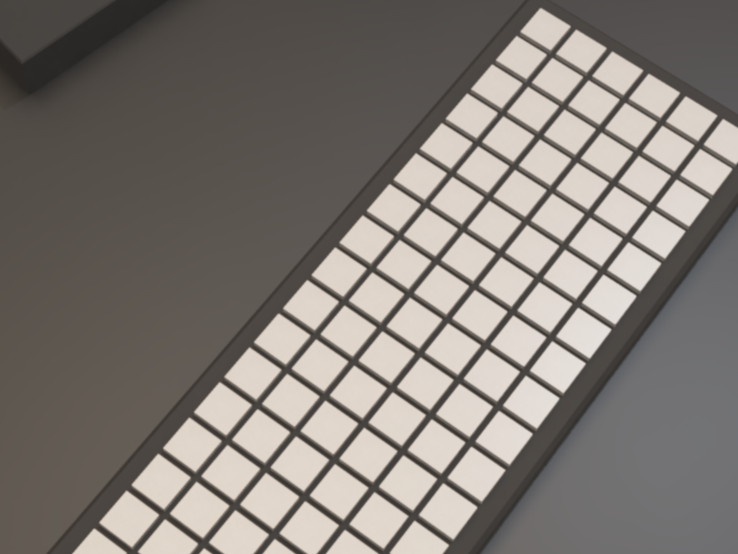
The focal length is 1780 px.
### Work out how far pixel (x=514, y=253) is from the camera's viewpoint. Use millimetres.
735

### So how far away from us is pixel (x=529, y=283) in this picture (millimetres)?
730

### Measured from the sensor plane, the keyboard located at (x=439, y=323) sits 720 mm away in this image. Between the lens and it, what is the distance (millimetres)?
720

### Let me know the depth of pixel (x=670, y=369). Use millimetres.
732

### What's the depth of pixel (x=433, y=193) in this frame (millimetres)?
749

